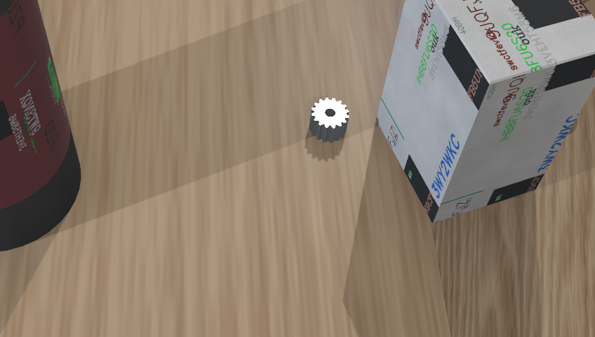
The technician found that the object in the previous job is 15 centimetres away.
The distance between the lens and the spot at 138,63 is 52 centimetres.
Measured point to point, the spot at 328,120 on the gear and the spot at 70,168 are 14.6 centimetres apart.
